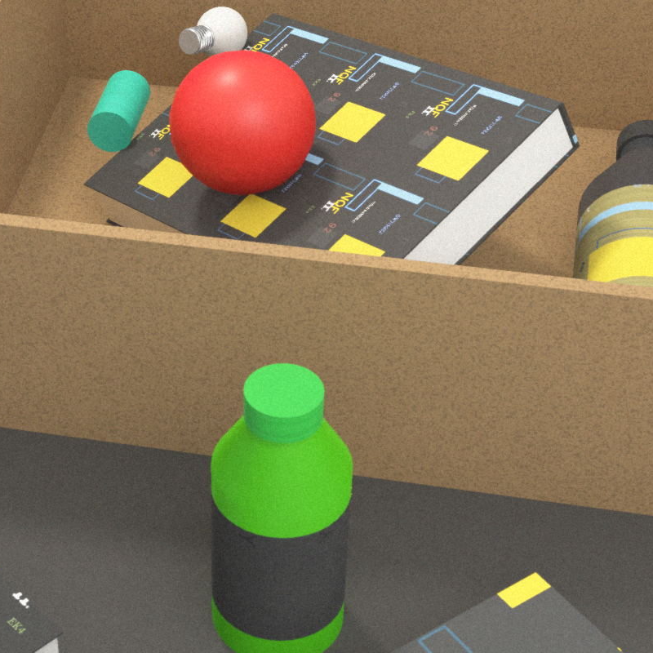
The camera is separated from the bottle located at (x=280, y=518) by 691 millimeters.
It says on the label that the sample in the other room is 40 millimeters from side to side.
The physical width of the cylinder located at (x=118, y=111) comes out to 23 millimeters.
